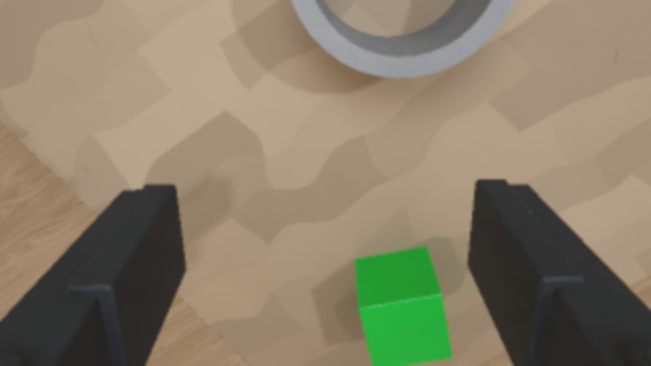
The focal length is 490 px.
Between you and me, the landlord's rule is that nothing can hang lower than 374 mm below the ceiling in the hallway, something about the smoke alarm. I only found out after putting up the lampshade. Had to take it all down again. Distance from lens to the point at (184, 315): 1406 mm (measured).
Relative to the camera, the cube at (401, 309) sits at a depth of 312 mm.
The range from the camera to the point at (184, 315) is 1406 mm.
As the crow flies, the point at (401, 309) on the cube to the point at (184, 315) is 1208 mm.
